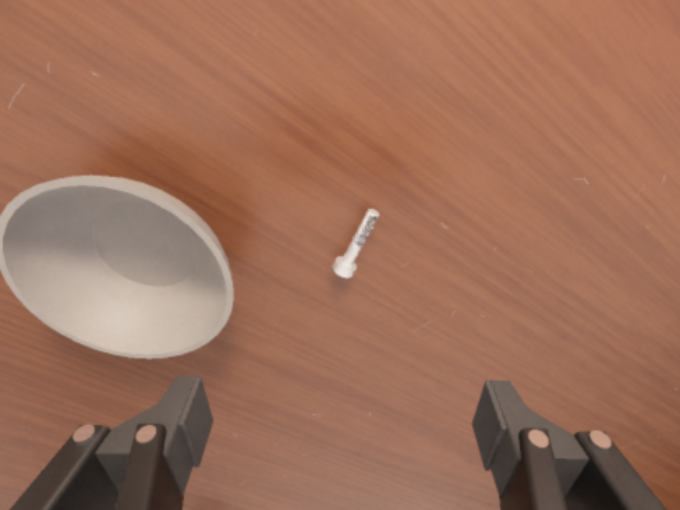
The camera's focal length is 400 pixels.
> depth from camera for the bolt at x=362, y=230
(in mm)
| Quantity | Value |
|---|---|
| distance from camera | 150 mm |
150 mm.
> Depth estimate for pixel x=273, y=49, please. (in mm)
~121 mm.
